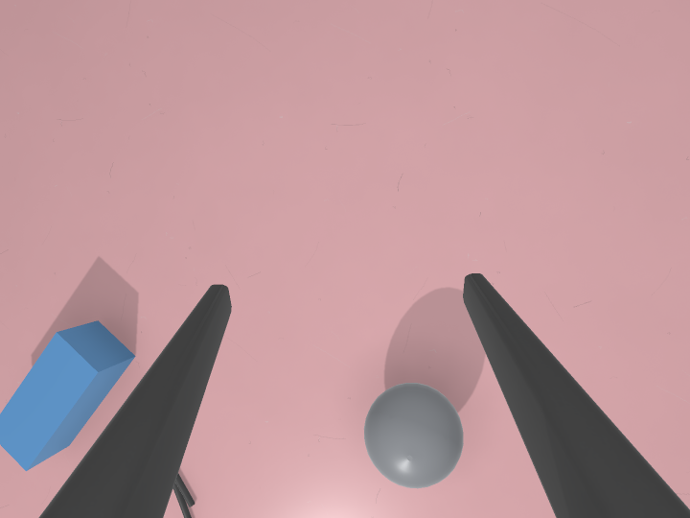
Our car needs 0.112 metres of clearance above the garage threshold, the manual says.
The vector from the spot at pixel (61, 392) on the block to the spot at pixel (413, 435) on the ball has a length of 0.273 metres.
